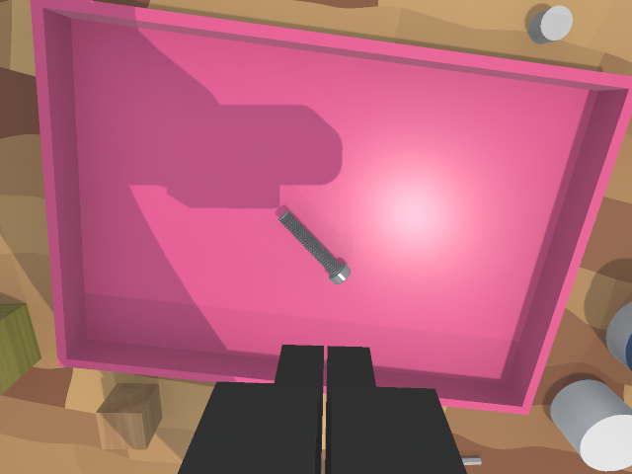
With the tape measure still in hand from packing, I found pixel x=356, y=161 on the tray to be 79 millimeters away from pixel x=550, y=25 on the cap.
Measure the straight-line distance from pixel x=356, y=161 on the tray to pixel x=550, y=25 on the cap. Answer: 79 millimeters
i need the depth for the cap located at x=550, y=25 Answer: 136 millimeters
